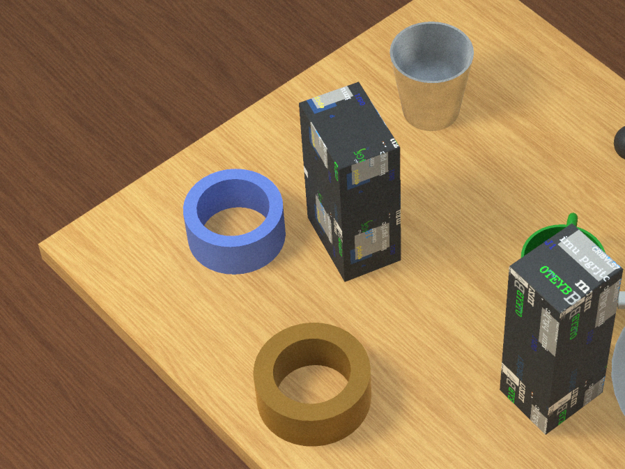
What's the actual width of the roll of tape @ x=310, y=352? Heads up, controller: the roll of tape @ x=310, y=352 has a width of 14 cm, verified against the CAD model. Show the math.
Real span ~ 14.0 cm (given)
There's nothing to calculate: the width is 14.0 cm.
